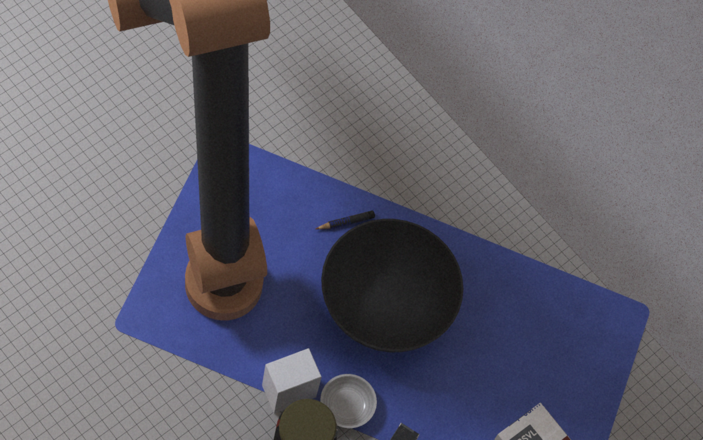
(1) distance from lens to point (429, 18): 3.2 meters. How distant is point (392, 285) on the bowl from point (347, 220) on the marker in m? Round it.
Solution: 0.1
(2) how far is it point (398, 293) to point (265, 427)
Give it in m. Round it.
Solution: 0.3
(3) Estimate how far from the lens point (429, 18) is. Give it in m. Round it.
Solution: 3.2
